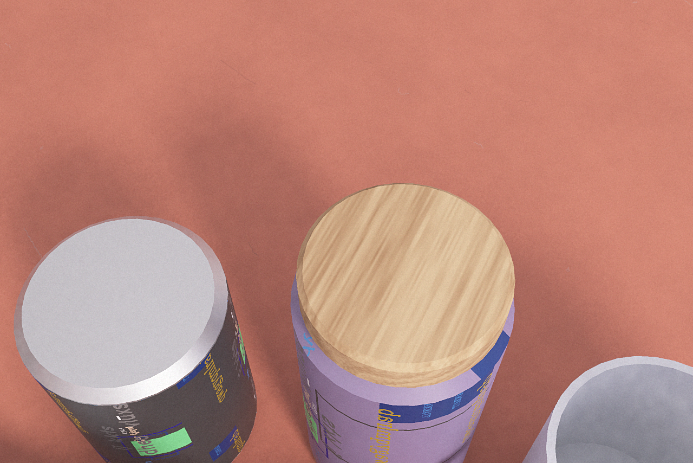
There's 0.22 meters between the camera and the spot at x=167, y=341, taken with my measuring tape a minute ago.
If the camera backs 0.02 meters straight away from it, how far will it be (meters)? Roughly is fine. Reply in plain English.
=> That comes to 0.24 meters.
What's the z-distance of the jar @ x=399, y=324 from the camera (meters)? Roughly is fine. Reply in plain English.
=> 0.19 meters from the camera.
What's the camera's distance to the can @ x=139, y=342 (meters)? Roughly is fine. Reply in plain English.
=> 0.22 meters from the camera.
